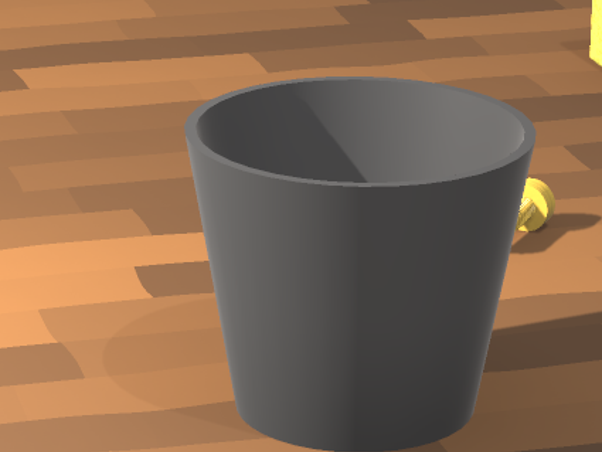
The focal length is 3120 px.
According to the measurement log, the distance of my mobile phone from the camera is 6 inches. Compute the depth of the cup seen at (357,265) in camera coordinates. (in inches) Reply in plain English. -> The distance between the lens and the cup seen at (357,265) is 30.5 inches.
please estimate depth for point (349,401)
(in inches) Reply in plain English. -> Relative to the camera, point (349,401) sits at a depth of 31.3 inches.
